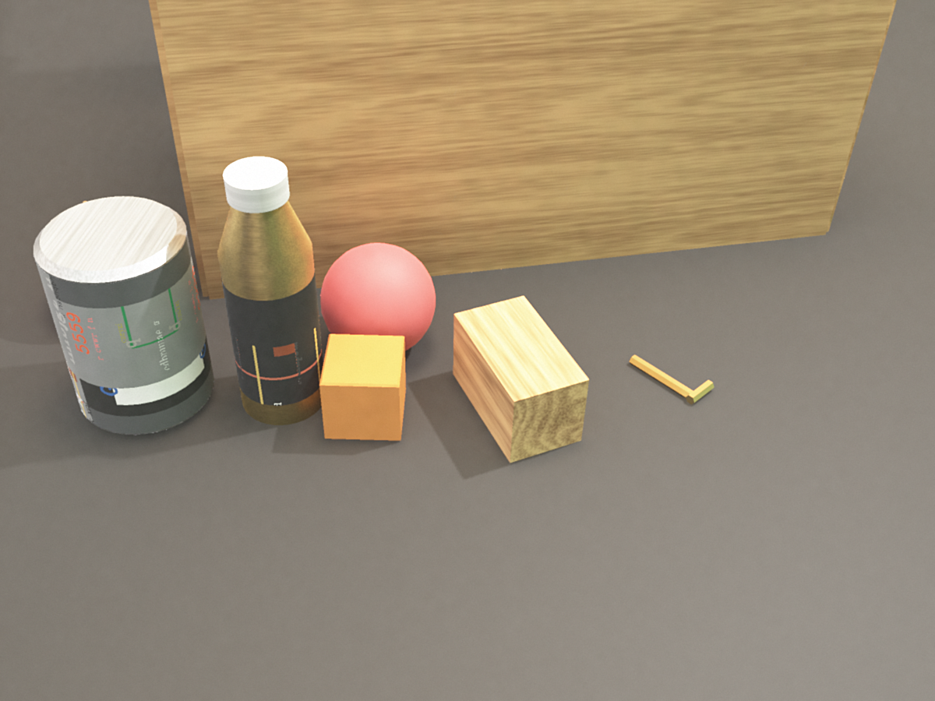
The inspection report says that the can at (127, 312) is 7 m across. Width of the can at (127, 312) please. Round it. About 7 centimeters, going by the photo. Is 7 m a typo?
